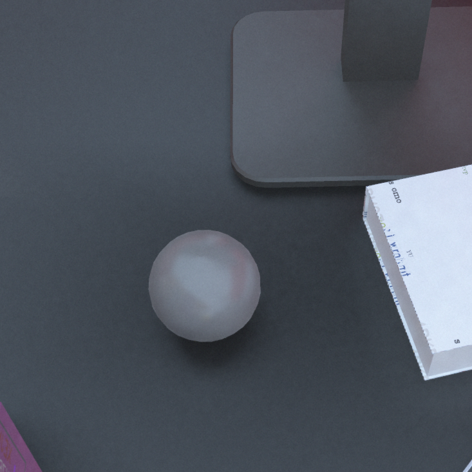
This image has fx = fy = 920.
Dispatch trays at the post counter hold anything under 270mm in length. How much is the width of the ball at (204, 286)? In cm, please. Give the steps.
Distance from the camera ≈ 53.4 cm
Edge pixels: (149, 285), (259, 285)
Span in the image = 259 - 149 = 110 px
Real span = distance from the camera · span in the image / focal length = 53.4 · 110 / 920 = 6.4 cm
